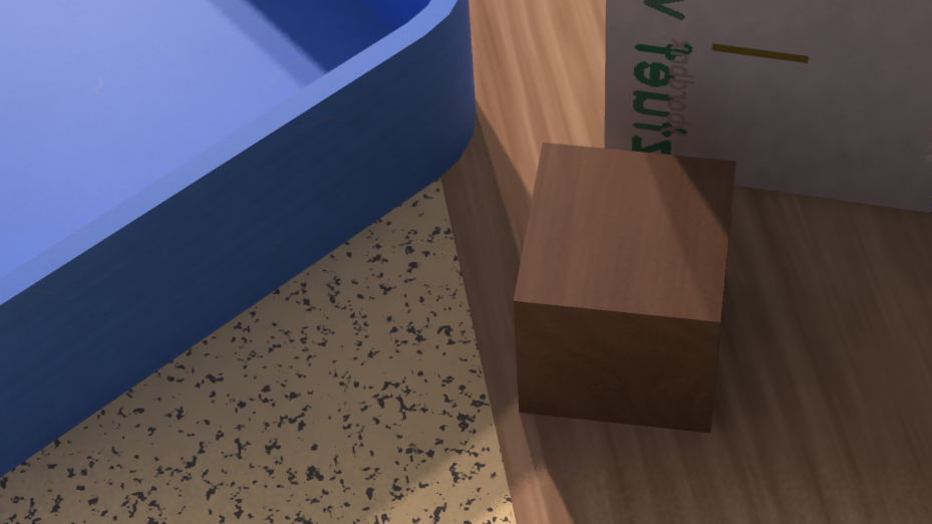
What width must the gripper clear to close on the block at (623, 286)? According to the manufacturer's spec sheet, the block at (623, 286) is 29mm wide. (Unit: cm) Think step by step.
Actual size = 2.9 cm, as given
So the width is 2.9 cm.
